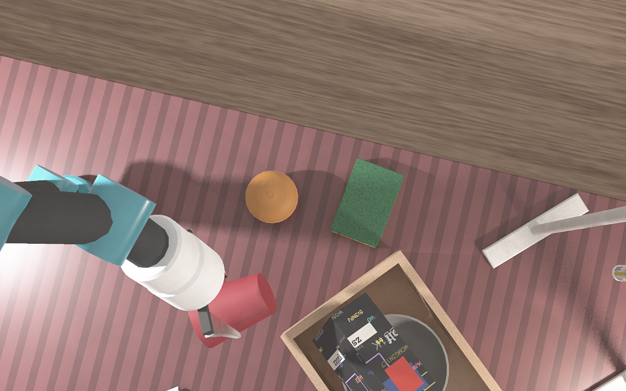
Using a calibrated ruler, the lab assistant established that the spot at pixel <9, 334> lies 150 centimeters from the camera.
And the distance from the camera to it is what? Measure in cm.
150 centimeters

